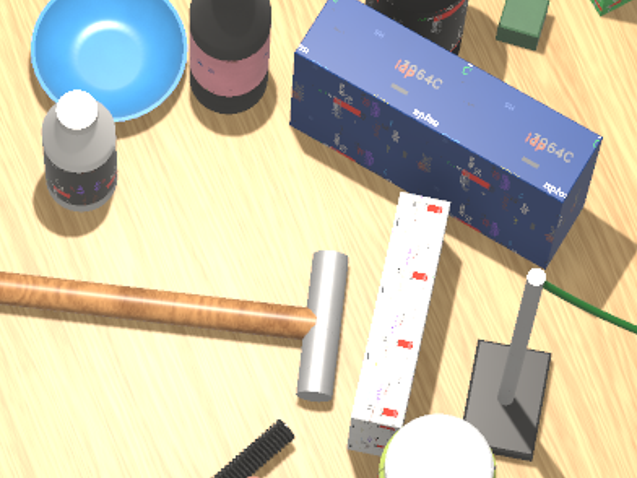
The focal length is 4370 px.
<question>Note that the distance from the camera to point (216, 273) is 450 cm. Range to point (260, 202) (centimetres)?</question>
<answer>453</answer>
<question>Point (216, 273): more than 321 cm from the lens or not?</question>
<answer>yes</answer>
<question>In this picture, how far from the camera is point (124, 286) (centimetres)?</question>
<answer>446</answer>
